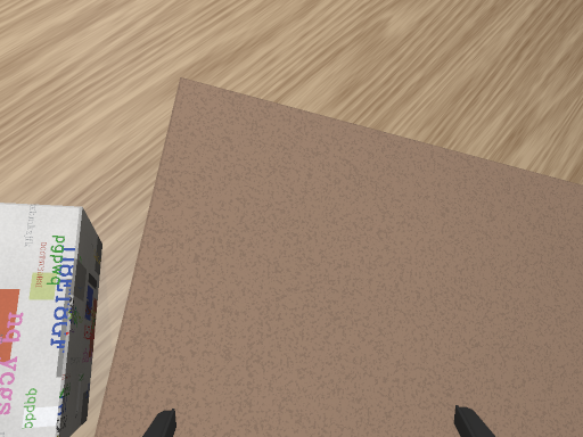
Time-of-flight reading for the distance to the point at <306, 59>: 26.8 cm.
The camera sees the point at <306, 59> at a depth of 26.8 cm.
